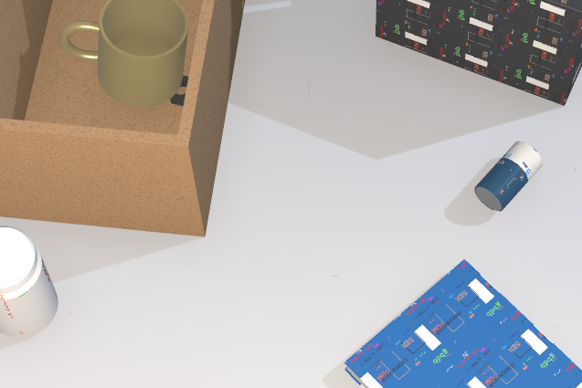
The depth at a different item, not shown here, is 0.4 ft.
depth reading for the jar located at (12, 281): 4.3 ft
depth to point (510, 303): 4.6 ft
